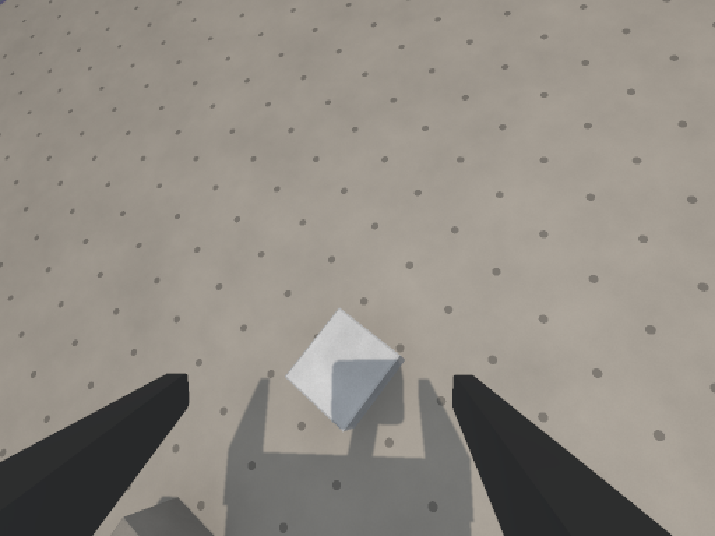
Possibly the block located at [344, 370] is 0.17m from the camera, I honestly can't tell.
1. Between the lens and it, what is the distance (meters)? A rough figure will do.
0.23m.
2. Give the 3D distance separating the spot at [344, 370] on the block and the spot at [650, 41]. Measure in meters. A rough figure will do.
0.35m.
